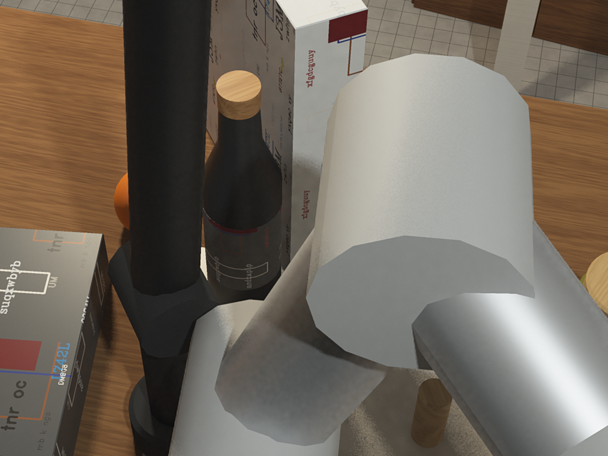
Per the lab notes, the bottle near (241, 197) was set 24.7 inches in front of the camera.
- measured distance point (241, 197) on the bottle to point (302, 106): 2.4 inches.
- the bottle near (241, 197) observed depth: 24.7 inches.
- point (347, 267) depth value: 14.2 inches.
